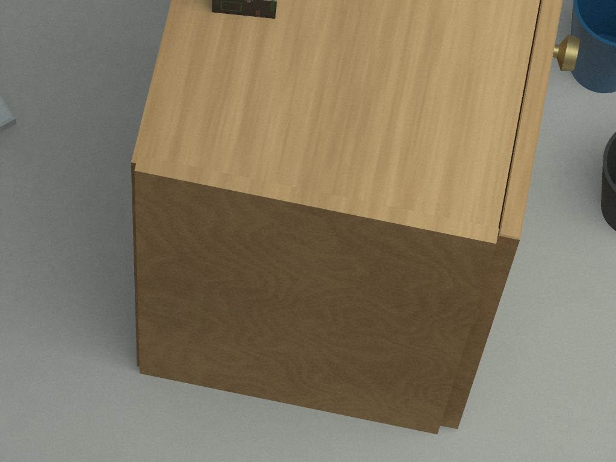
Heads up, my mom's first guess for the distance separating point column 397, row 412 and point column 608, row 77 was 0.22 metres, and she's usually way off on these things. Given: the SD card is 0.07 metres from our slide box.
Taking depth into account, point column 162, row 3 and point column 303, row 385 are 0.37 metres apart.
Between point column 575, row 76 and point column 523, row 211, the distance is 0.48 metres.
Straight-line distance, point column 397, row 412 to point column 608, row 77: 0.34 metres.
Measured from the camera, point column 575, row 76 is 2.08 metres away.
